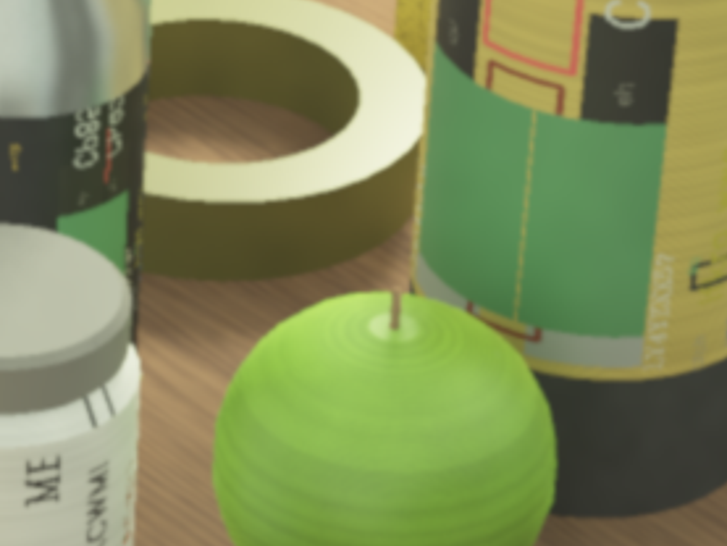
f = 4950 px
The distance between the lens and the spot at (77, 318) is 105.3 centimeters.
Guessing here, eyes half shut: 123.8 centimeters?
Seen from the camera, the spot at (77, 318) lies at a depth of 105.3 centimeters.
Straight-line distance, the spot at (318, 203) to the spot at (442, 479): 17.6 centimeters.
